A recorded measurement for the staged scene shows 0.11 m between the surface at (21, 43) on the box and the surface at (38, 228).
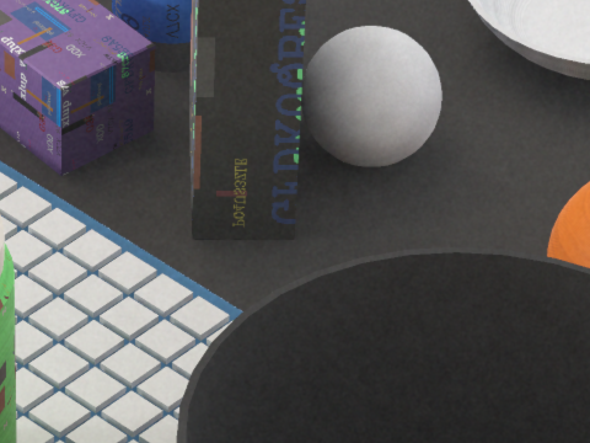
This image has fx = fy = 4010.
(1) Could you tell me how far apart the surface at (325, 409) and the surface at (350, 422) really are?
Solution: 0.02 m
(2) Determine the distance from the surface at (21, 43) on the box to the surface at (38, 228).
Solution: 0.11 m
